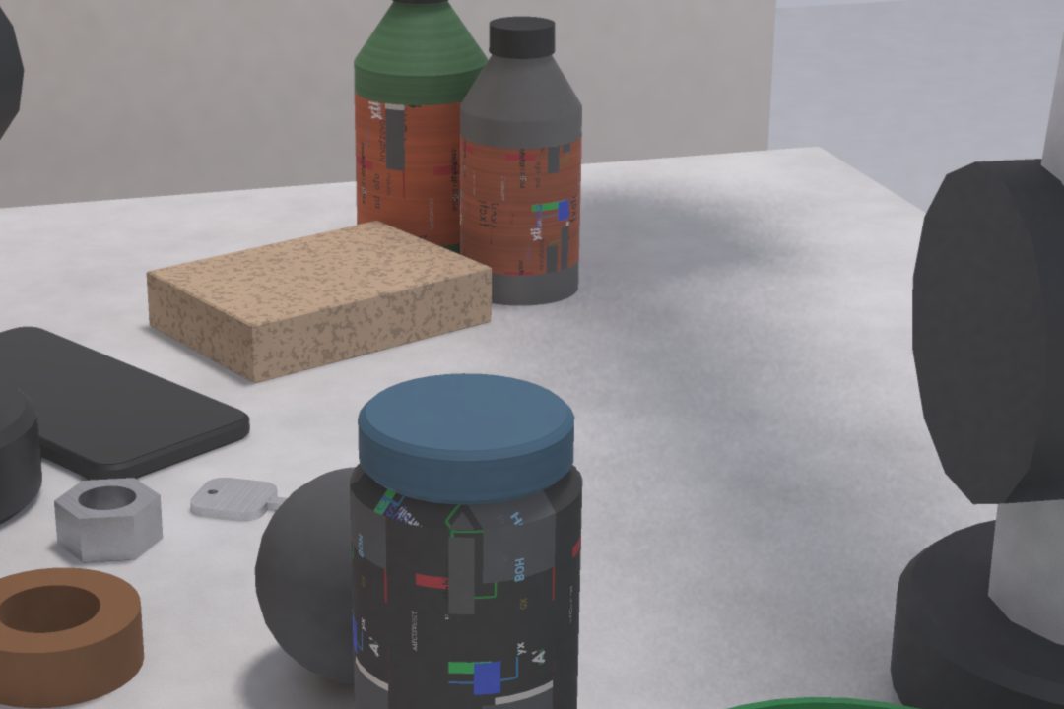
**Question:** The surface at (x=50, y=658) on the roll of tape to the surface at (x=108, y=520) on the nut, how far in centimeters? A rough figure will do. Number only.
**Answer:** 10

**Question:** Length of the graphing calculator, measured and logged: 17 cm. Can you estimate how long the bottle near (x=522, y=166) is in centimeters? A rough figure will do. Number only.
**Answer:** 13

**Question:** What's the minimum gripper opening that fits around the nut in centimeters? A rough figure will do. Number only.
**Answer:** 4

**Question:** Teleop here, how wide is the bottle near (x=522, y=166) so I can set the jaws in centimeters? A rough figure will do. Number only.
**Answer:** 5

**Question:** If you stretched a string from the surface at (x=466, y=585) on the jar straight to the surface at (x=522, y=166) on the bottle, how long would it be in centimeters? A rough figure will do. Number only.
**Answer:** 44

